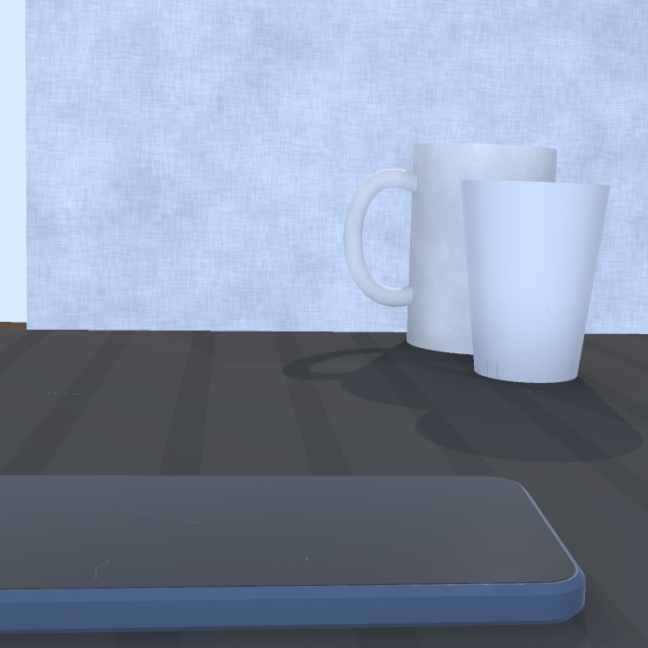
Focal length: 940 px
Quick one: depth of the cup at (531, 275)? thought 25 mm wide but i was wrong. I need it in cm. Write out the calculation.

Actual size ≈ 5.4 cm
Edge pixels: (468, 279), (592, 284)
Apparent size = sqrt((592 - 468)^2 + (284 - 279)^2) = 124 px
Depth = focal length * actual size / apparent size = 940 * 5.4 / 124 = 40.9 cm
